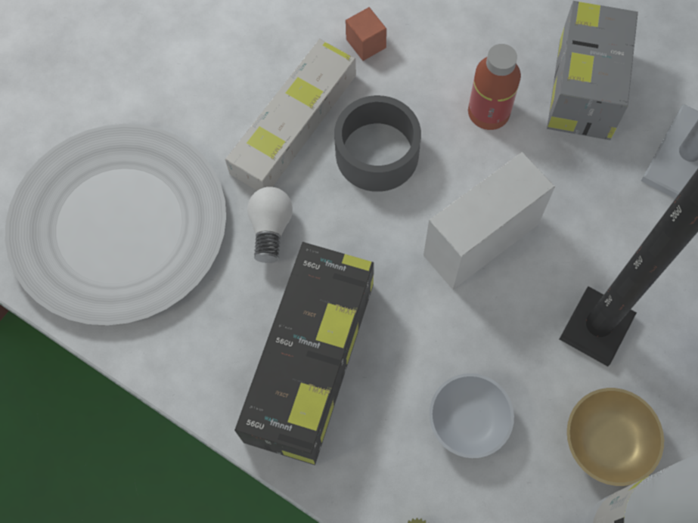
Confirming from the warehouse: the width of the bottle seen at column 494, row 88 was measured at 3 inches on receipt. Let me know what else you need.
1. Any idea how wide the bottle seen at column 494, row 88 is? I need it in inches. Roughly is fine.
3 inches
